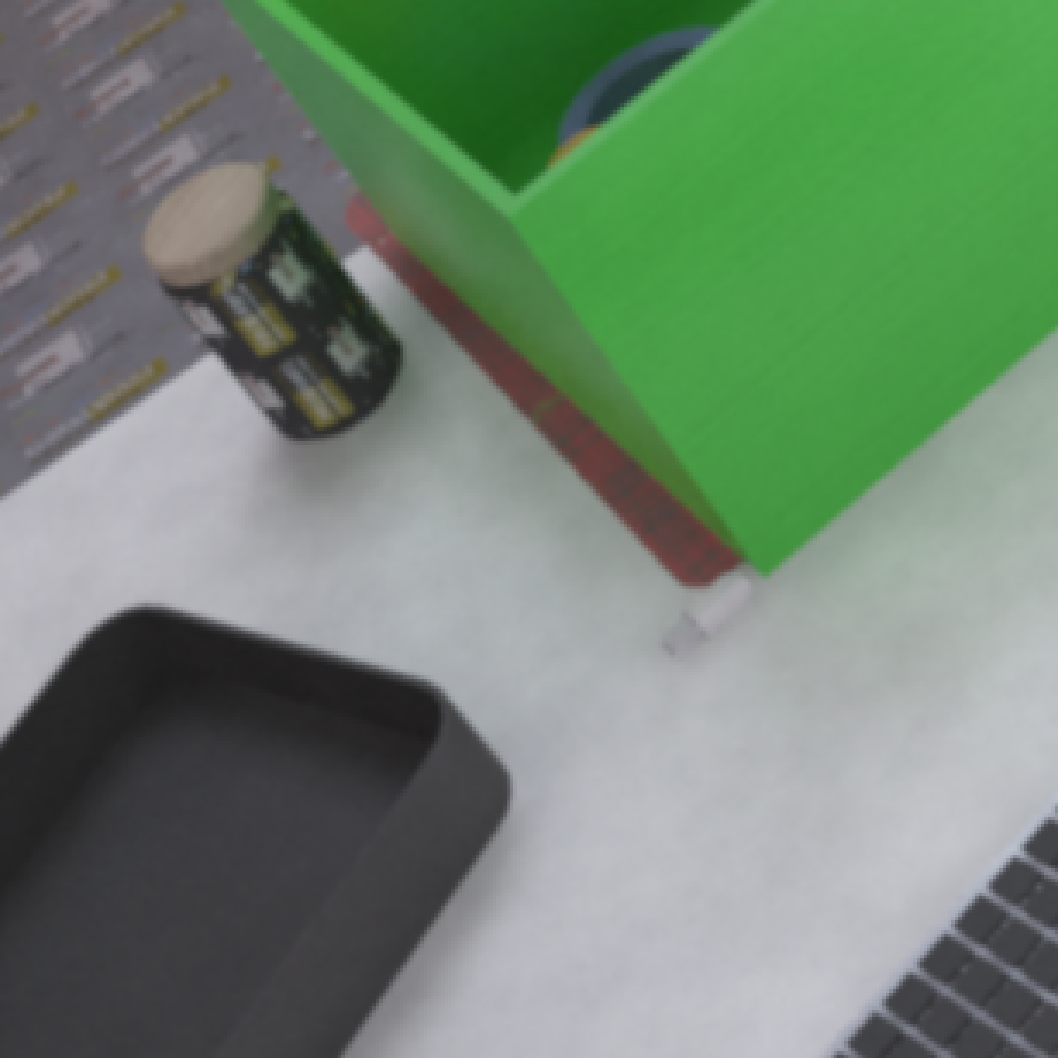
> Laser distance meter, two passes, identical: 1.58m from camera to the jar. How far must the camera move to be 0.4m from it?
It works out to 1.18m.
